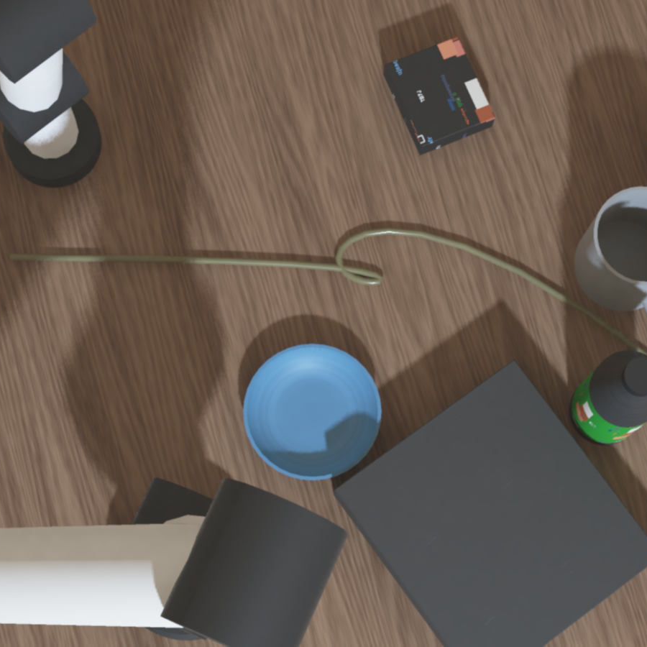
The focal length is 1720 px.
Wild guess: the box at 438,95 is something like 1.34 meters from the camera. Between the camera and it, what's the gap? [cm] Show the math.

Physical span ≈ 7.7 cm
Endpoints: (400, 112), (476, 78)
Span in pixels = sqrt((476 - 400)^2 + (112 - 78)^2) = 83 px
Distance = focal length * physical span / span in pixels = 1720 * 7.7 / 83 = 159.6 cm
